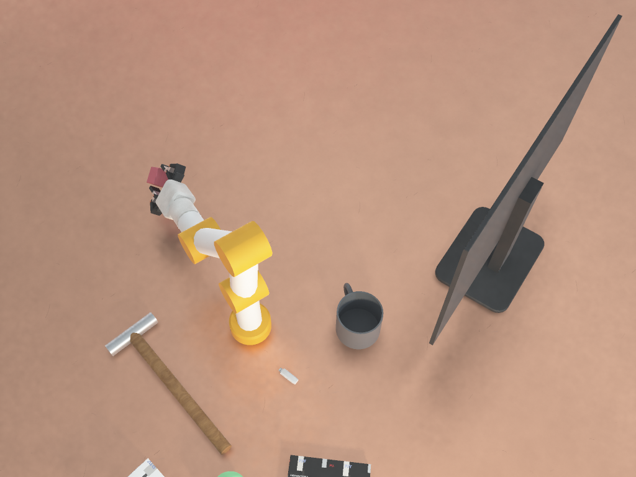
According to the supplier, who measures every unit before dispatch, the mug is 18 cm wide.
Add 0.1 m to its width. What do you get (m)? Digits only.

0.28

